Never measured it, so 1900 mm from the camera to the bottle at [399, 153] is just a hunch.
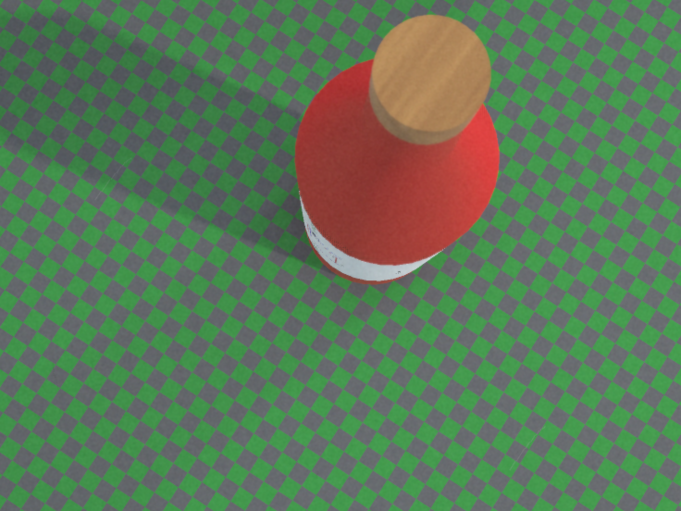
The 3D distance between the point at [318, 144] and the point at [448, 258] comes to 220 mm.
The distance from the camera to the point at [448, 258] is 543 mm.
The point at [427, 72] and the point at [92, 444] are 361 mm apart.
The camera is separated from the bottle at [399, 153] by 279 mm.
